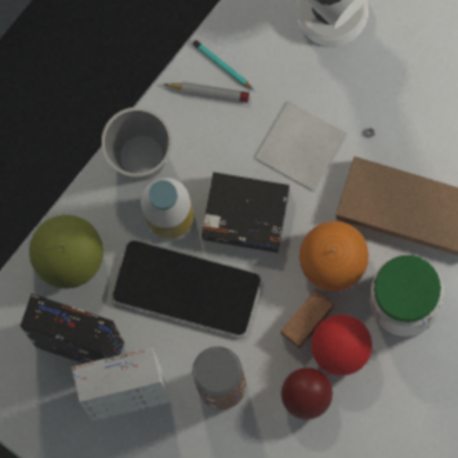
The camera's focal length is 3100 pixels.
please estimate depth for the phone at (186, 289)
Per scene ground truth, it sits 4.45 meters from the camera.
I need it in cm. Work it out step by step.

Depth = 445.0 cm (from the question)
There's nothing to calculate: the depth is 445.0 cm.
